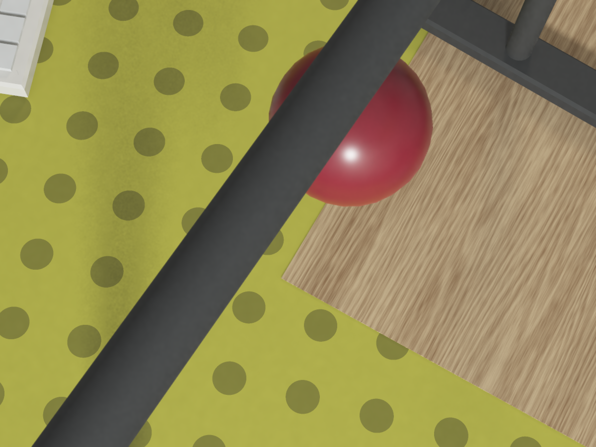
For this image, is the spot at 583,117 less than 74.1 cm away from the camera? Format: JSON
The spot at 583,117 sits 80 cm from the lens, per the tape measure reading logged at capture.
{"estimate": false}

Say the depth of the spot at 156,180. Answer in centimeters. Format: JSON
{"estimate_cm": 78.1}

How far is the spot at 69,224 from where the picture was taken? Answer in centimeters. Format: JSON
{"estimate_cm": 76.7}

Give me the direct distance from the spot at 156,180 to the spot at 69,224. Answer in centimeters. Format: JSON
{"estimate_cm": 6.9}

